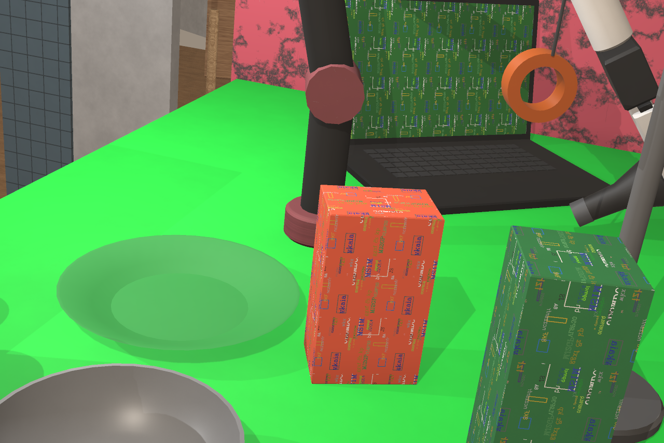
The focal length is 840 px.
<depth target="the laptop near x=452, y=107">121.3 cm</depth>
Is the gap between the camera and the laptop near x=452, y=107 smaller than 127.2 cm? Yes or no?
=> yes
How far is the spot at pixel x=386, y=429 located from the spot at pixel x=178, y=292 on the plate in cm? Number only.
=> 24.4
